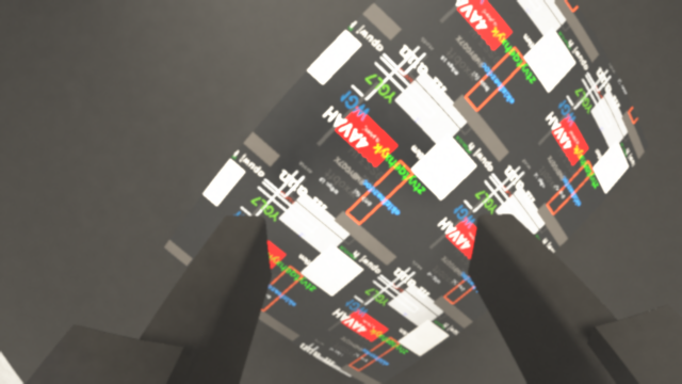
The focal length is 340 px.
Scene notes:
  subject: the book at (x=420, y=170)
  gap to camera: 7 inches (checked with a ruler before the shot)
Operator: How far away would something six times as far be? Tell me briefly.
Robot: It works out to 42 inches.
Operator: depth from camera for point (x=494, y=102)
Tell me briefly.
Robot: It's 6 inches away.
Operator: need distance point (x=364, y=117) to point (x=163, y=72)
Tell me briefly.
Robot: I get 5 inches.
